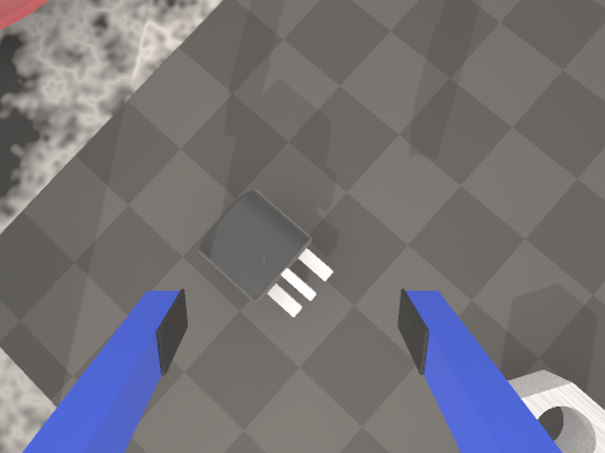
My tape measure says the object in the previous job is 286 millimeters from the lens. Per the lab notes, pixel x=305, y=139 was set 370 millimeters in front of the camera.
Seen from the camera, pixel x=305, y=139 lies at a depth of 370 millimeters.
